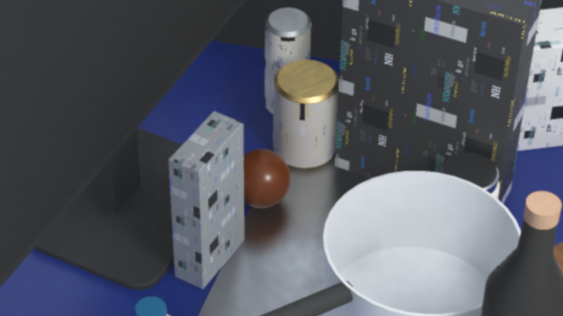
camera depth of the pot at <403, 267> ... 1.68 m
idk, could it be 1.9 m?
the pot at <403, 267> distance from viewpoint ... 1.68 m
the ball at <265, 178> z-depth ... 1.7 m
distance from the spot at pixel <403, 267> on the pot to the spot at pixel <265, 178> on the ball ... 0.18 m
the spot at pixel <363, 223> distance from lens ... 1.66 m
